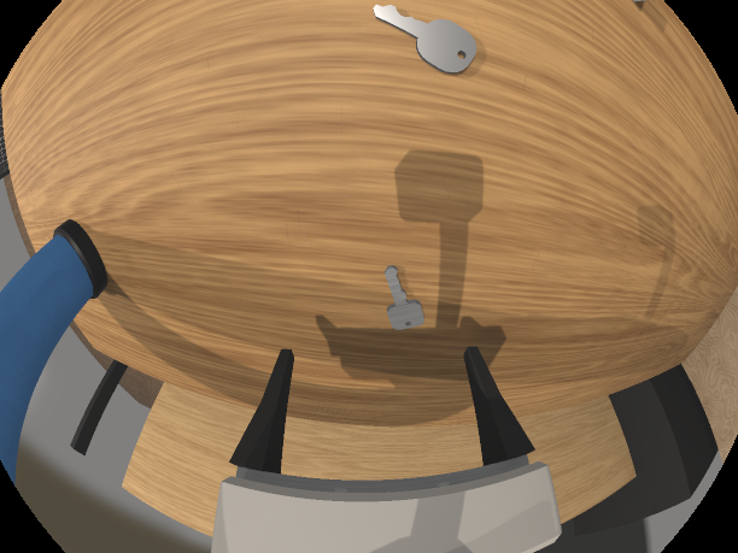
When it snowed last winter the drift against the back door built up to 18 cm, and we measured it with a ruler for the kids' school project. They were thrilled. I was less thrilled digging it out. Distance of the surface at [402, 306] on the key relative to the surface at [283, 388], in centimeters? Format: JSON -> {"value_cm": 9}
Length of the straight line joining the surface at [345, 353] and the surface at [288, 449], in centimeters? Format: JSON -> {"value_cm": 46}
